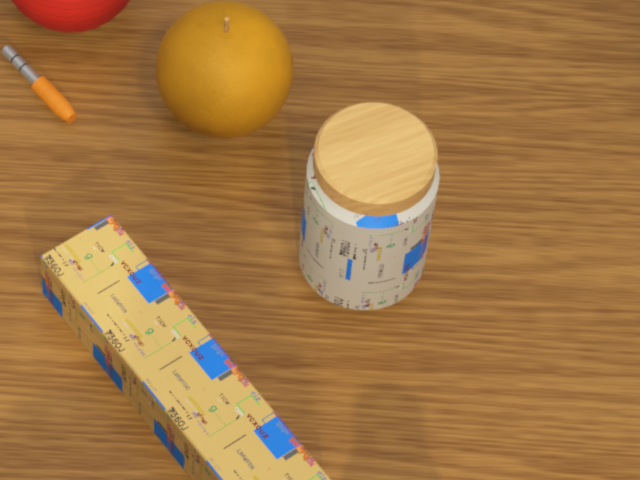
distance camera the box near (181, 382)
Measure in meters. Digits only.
1.3

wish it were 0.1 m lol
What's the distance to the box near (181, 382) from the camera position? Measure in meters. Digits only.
1.3

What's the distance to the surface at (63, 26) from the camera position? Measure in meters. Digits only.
1.4

